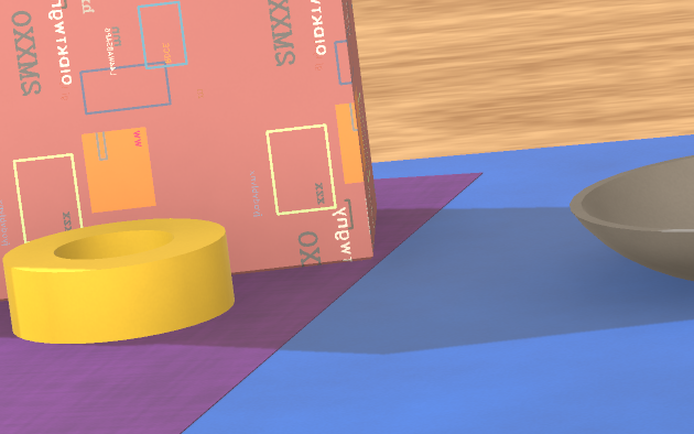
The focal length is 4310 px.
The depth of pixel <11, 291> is 112 centimetres.
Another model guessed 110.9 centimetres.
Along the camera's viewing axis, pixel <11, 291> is 112 centimetres out.
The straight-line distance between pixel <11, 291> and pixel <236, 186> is 7.5 centimetres.
